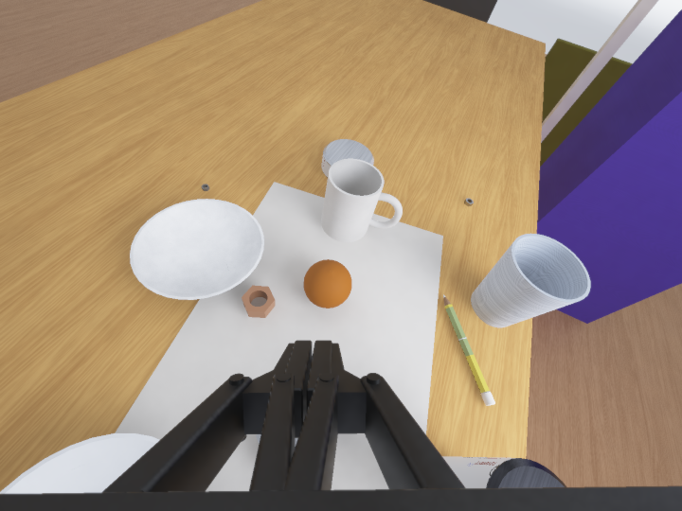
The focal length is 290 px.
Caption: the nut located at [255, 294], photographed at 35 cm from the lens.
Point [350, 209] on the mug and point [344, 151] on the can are 17 cm apart.
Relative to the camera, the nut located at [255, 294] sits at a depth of 35 cm.
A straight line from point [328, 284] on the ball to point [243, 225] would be 16 cm long.
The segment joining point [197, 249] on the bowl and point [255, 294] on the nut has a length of 10 cm.
